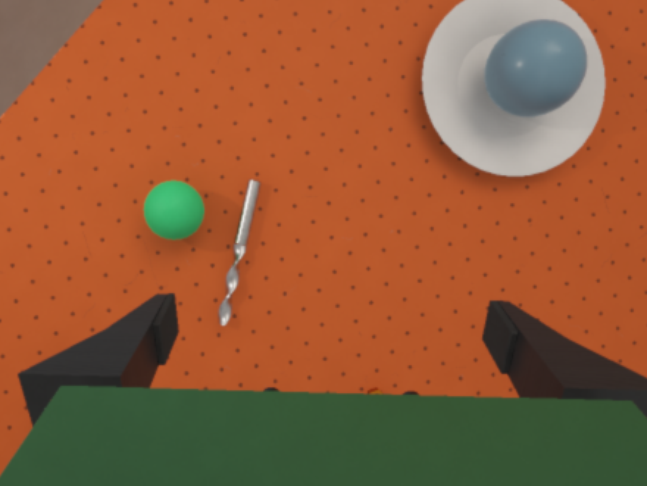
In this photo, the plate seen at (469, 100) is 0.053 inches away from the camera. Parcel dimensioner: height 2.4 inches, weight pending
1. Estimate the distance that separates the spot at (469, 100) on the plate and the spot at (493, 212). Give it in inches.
3.6 inches
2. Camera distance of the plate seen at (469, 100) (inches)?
That 0.053 inches doesn't fit this picture. I'd estimate 15.3 inches.
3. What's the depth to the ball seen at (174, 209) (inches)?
12.6 inches
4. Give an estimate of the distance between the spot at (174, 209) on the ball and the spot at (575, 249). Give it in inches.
12.6 inches
